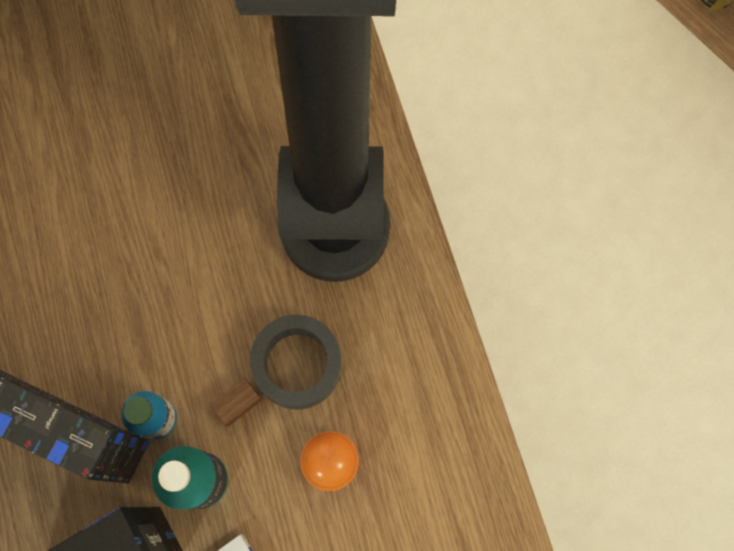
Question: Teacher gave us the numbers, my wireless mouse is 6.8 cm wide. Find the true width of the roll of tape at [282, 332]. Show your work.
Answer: Depth ≈ 118.0 cm
Edges: (250, 362), (341, 362)
Apparent size = 341 − 250 = 91 px
Focal length ≈ 990 px
Actual size = depth × apparent size ÷ focal length = 118.0 × 91 ÷ 990 = 10.8 cm
